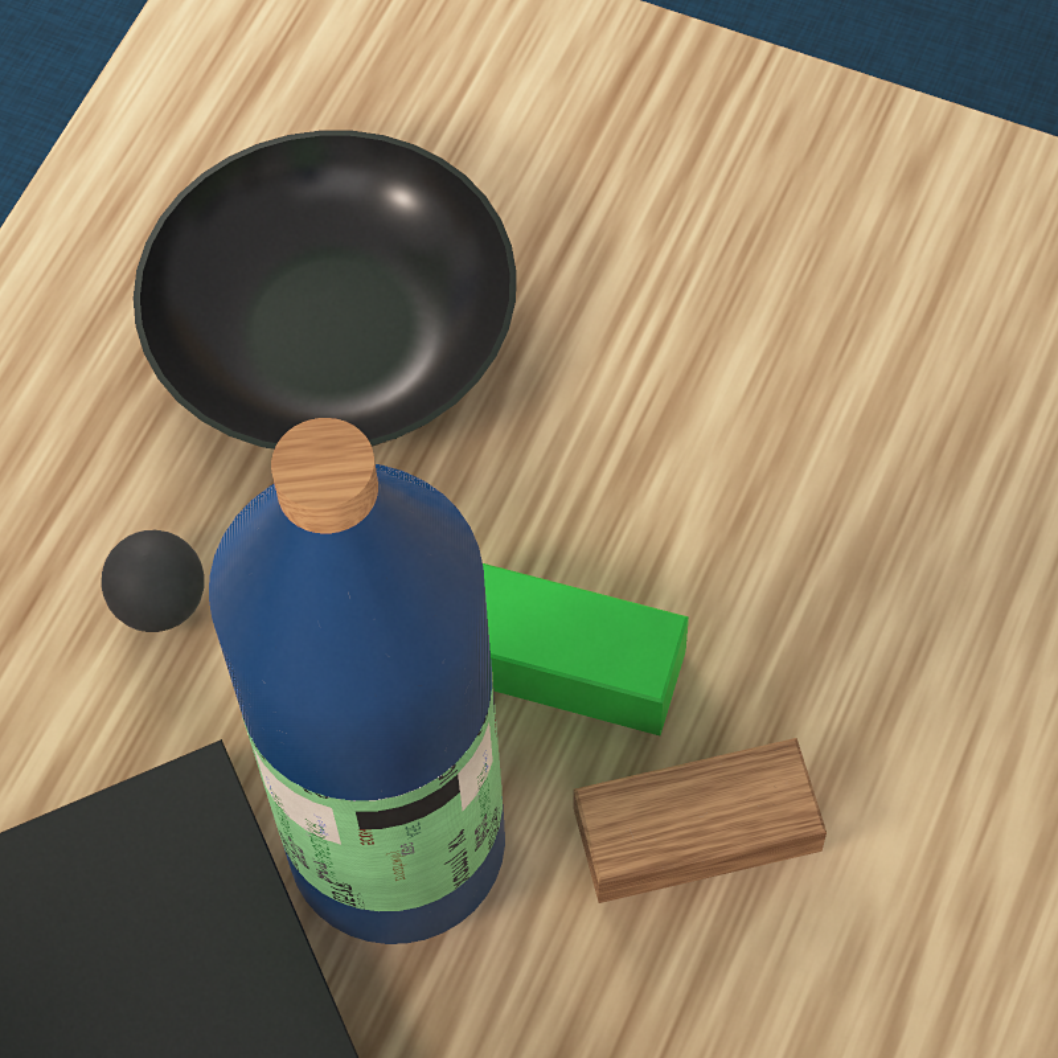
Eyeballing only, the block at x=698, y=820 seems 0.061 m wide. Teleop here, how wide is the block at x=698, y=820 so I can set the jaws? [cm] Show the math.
Distance ≈ 95.9 cm
Edges: (686, 764), (713, 876)
Apparent size = √((713 − 686)² + (876 − 764)²) = 115 px
Focal length ≈ 2440 px
Physical size = distance × apparent size / focal length = 95.9 × 115 / 2440 = 4.5 cm
